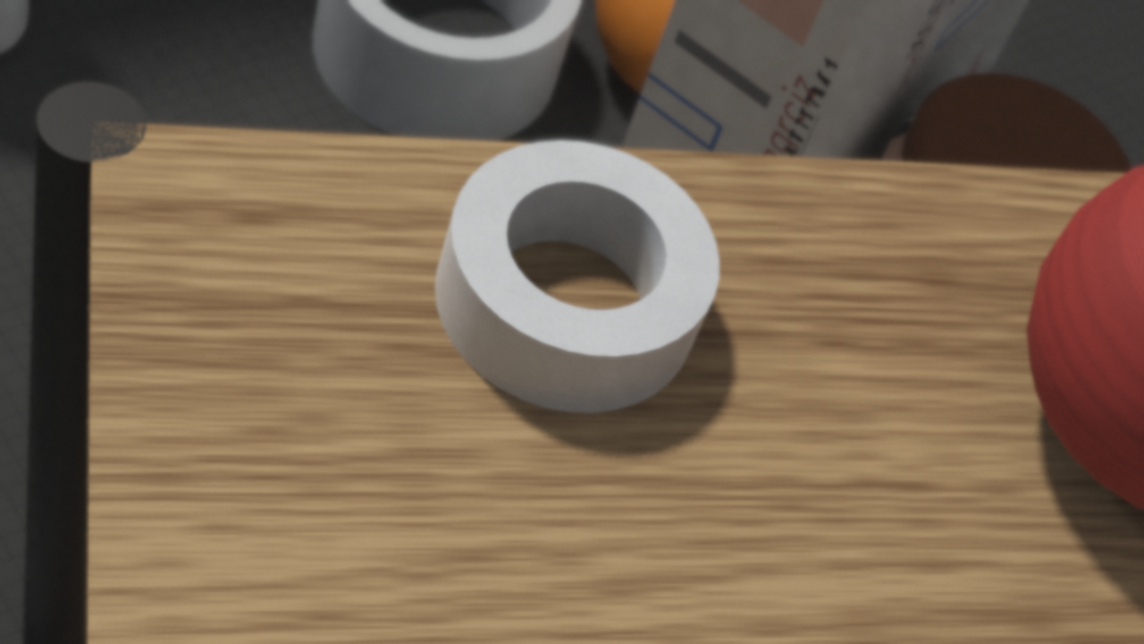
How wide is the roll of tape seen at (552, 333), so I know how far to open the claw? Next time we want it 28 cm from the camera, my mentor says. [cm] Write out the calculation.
Depth ≈ 39.2 cm
Edges: (447, 234), (702, 319)
Size in pixels = √((702 - 447)² + (319 - 234)²) = 269 px
Focal length ≈ 2050 px
Actual size = depth × size in pixels / focal length = 39.2 × 269 / 2050 = 5.1 cm
